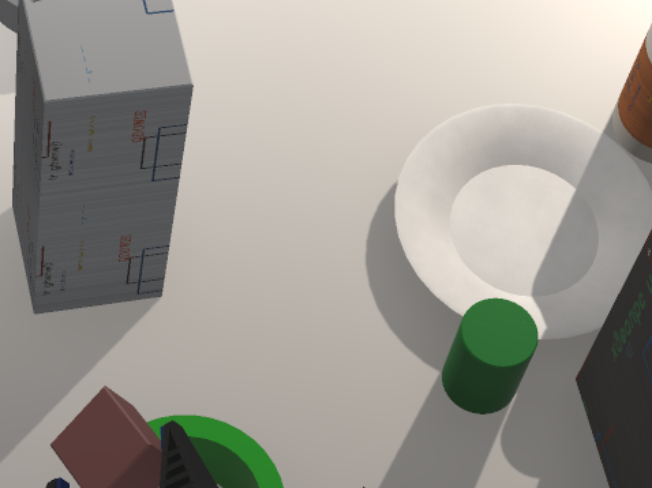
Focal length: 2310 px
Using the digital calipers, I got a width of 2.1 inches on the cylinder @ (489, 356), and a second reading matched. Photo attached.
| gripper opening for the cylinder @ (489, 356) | 2.1 inches. |
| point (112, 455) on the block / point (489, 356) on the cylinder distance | 18.9 inches. |
